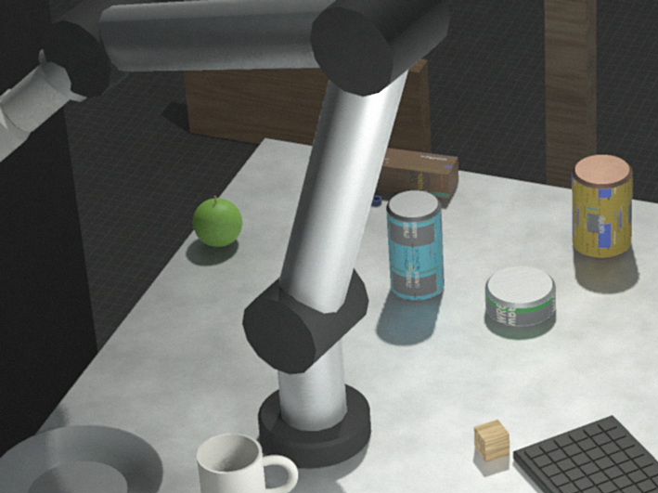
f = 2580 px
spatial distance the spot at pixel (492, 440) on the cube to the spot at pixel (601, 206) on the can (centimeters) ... 41
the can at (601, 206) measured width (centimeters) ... 7
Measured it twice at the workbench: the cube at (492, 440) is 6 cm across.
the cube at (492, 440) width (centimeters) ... 6
